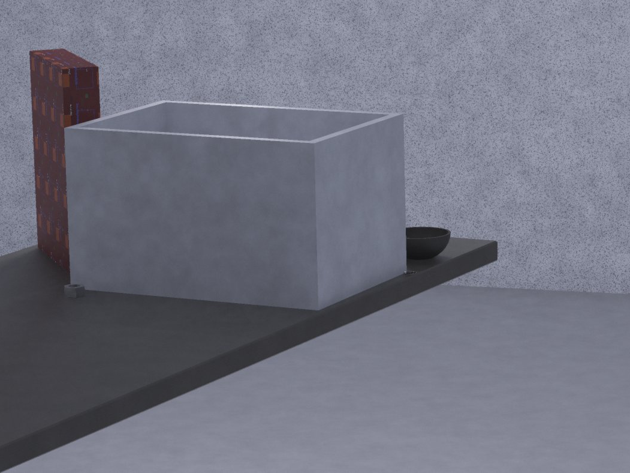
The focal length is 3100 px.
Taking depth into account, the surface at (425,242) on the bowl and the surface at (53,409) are 0.9 meters apart.
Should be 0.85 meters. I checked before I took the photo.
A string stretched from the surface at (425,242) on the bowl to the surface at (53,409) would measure 0.85 meters.
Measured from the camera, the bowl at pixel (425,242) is 4.06 meters away.
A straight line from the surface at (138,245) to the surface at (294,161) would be 0.26 meters long.
